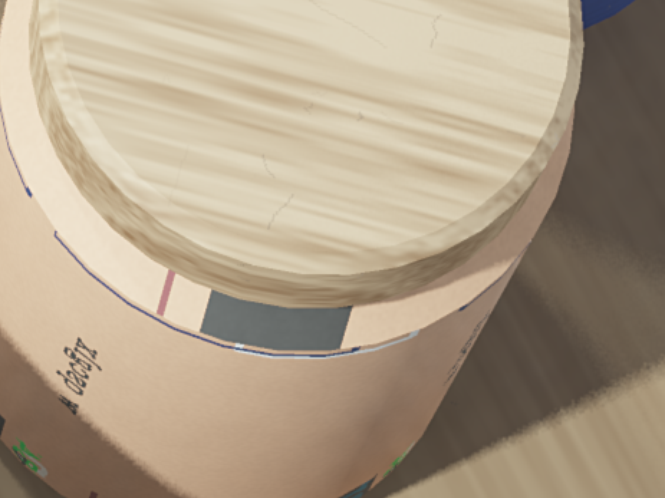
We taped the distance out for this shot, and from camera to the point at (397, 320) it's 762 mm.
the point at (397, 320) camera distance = 762 mm.
